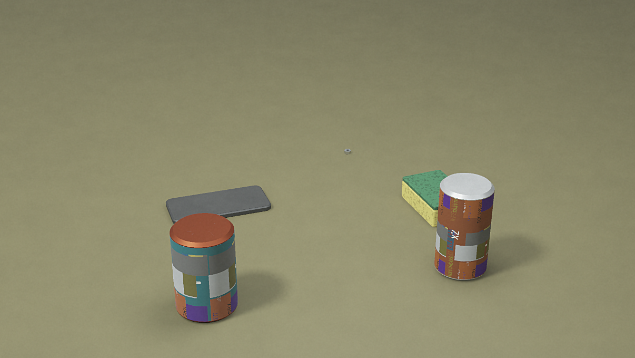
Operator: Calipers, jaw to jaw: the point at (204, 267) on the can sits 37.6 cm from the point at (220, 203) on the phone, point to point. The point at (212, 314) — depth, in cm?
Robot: around 143.2 cm
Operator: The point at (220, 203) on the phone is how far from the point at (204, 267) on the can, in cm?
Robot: 37.6 cm
